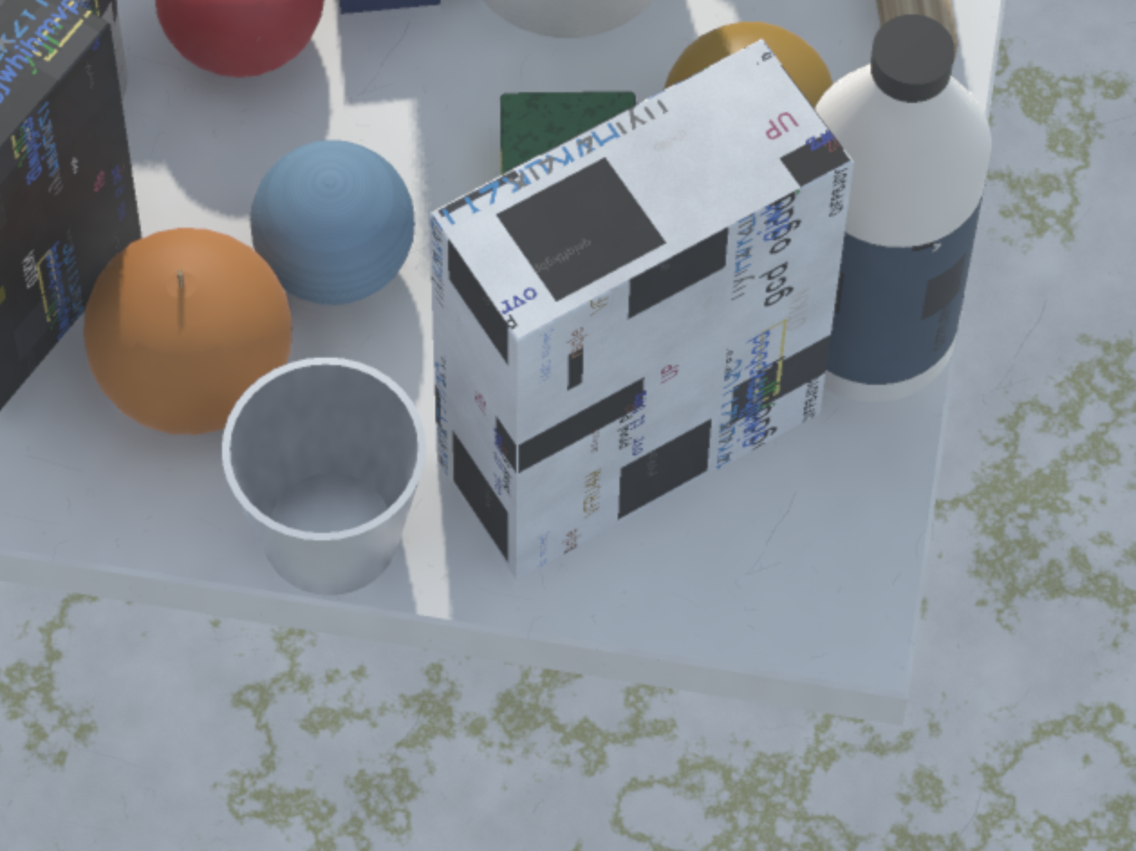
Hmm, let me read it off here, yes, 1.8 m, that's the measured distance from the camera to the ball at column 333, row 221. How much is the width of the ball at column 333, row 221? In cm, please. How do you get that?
Depth = 180.0 cm, as given
Edges: (271, 266), (398, 174)
Size in pixels = sqrt((398 - 271)**2 + (266 - 174)**2) = 157 px
Focal length ~ 4420 px
Real size = depth * size in pixels / focal length = 180.0 * 157 / 4420 = 6.4 cm
